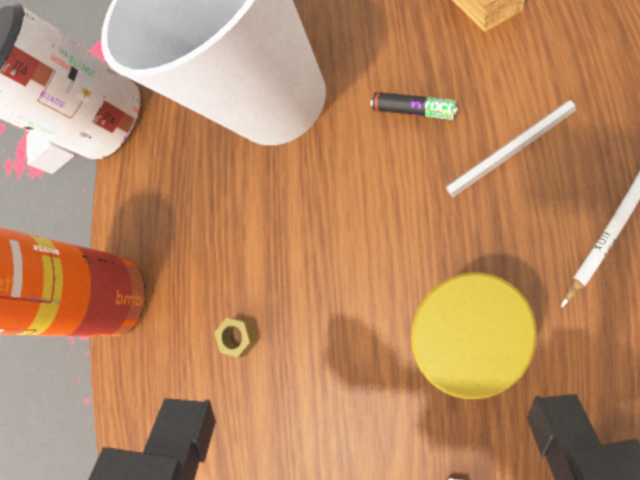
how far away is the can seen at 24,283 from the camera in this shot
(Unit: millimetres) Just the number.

175

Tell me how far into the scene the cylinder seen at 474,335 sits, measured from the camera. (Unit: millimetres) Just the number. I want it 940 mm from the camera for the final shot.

156

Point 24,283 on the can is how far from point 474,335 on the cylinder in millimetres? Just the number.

197

